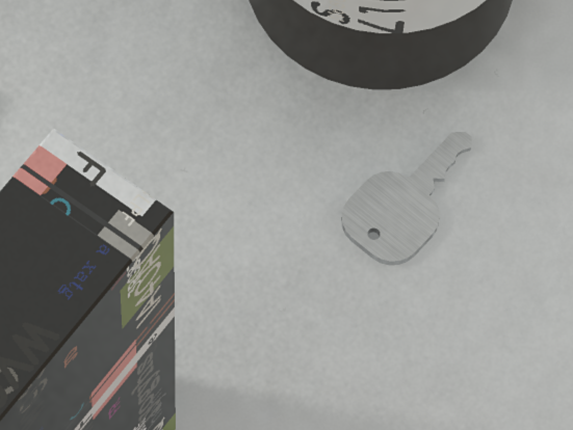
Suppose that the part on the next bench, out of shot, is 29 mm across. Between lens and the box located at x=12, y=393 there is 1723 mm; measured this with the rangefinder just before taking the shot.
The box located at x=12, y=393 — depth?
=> 1723 mm
